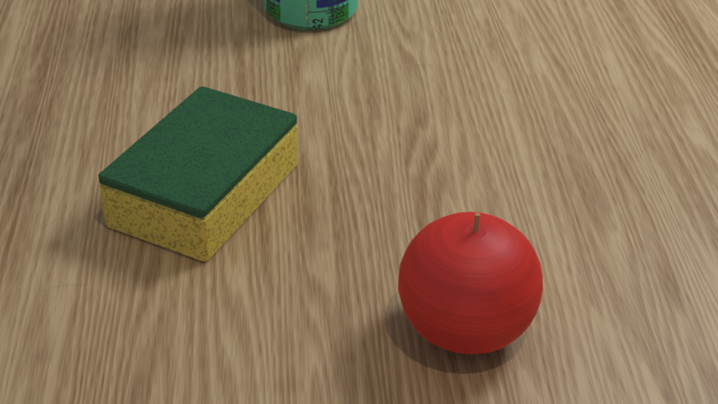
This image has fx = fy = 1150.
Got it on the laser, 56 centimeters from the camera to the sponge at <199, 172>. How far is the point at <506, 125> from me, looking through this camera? around 65.8 centimeters
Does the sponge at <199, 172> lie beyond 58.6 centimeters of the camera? no
